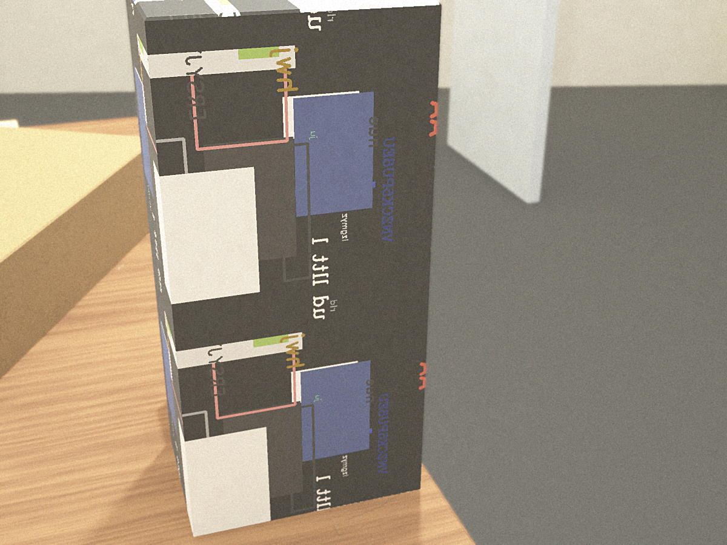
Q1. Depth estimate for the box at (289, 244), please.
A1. about 285 mm

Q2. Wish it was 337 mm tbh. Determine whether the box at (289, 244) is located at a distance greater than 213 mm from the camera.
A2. yes

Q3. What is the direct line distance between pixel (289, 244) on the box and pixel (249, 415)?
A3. about 62 mm

